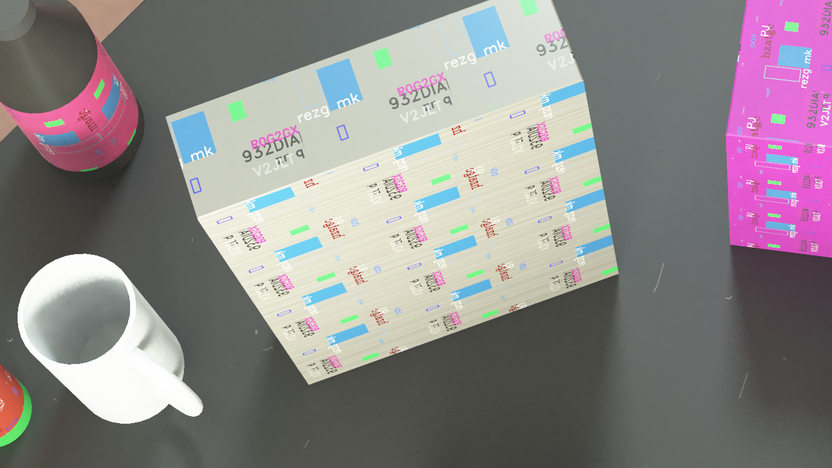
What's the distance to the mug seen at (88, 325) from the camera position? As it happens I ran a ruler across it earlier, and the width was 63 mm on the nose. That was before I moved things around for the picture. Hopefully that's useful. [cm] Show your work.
Physical size = 6.3 cm (as stated)
Edge pixels: (65, 386), (155, 312)
Apparent size = √((155 − 65)² + (386 − 312)²) = 117 px
Focal length ≈ 2330 px
Depth = focal length × physical size ÷ apparent size = 2330 × 6.3 ÷ 117 = 125.5 cm
